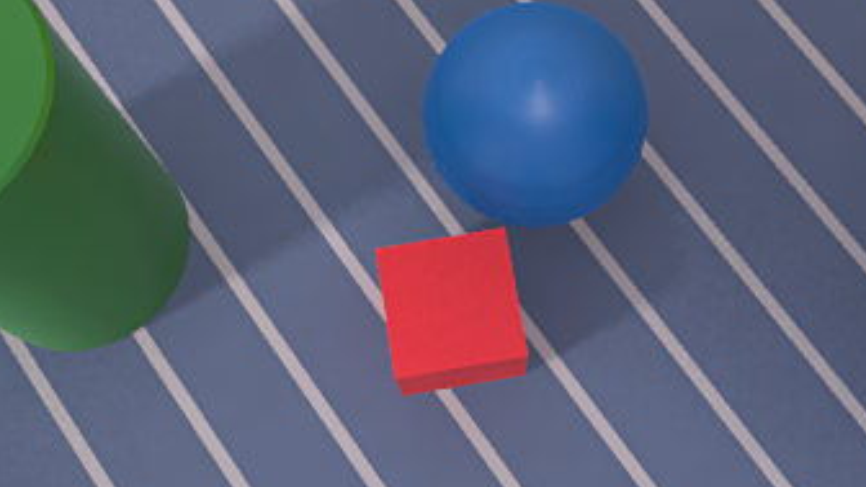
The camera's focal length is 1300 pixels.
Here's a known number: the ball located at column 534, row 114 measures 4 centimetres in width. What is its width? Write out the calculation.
True size ≈ 4.0 cm (given)
There's nothing to calculate: the width is 4.0 cm.
